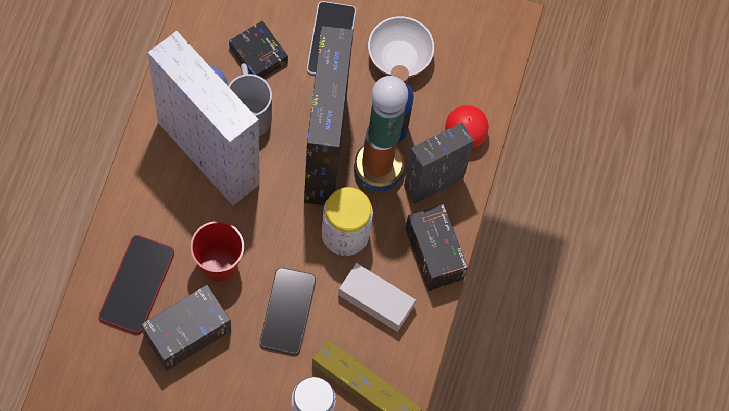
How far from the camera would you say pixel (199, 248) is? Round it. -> About 3 m.
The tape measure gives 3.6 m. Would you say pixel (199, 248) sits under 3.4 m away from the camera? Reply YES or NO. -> NO.
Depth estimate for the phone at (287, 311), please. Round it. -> About 3.6 m.
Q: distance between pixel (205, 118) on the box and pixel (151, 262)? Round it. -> About 0.4 m.
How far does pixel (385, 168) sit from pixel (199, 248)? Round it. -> About 0.4 m.
